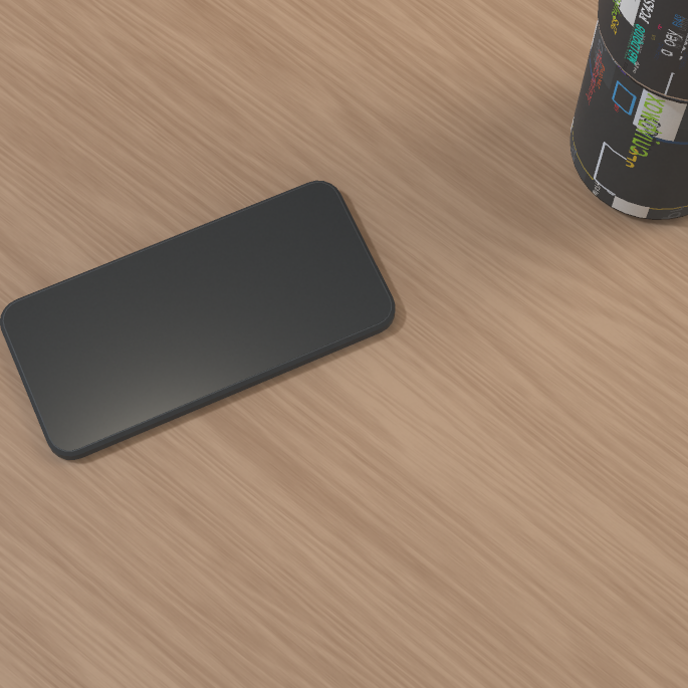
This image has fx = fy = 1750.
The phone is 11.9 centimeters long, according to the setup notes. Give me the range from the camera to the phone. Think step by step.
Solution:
Real size ≈ 11.9 cm (from the question)
Edges: (25, 388), (368, 248)
Size in the image = sqrt((368 - 25)^2 + (388 - 248)^2) = 370 px
Distance = focal length * real size / size in the image = 1750 * 11.9 / 370 = 56.3 cm
